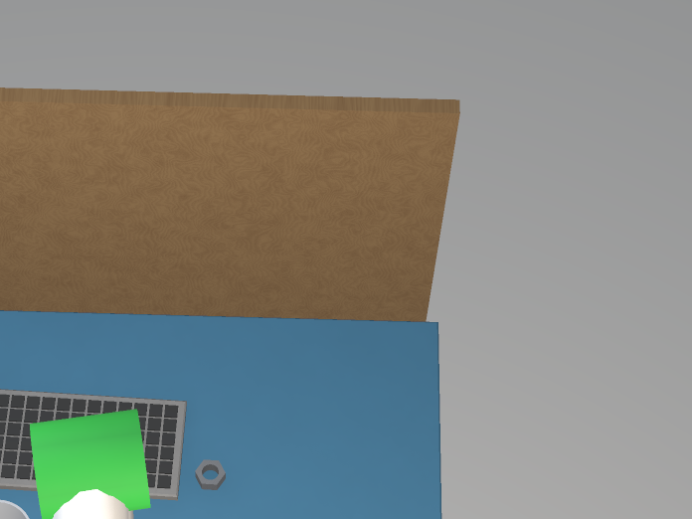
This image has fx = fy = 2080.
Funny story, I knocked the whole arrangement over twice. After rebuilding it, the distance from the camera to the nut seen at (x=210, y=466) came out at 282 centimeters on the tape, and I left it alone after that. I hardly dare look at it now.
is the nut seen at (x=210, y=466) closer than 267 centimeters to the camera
No
